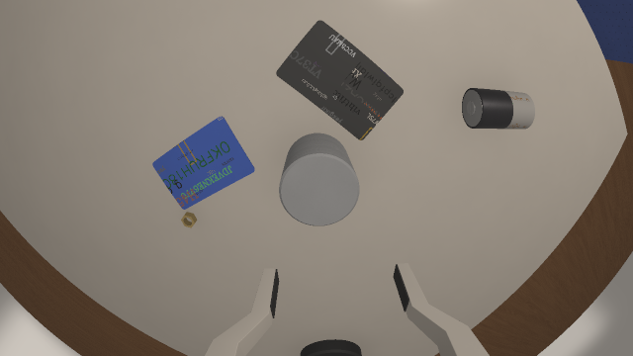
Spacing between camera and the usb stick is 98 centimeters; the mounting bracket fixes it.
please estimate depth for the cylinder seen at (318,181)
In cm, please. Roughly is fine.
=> 16 centimeters
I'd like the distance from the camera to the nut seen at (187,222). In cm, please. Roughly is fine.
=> 23 centimeters
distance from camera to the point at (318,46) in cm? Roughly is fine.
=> 18 centimeters
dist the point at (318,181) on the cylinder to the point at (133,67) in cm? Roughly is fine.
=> 19 centimeters
